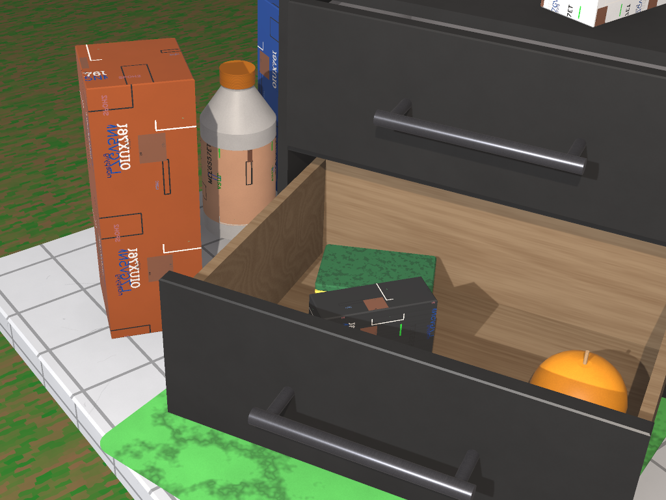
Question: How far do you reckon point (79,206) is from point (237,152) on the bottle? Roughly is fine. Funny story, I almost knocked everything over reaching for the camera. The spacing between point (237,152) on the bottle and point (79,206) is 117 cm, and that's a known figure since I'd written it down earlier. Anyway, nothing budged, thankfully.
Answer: 117 cm

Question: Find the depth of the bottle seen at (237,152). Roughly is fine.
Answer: 66 cm

